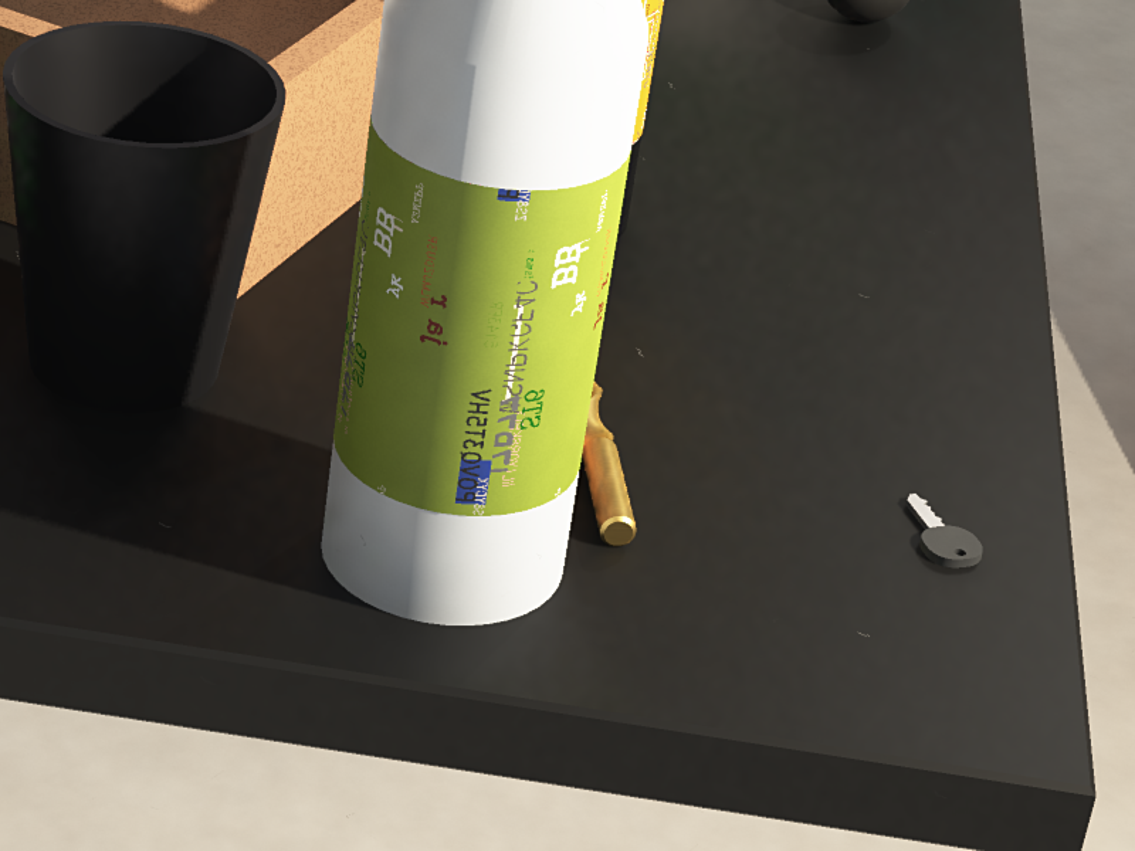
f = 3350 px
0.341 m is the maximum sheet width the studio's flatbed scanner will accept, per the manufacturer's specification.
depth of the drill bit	1.078 m
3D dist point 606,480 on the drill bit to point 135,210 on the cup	0.173 m
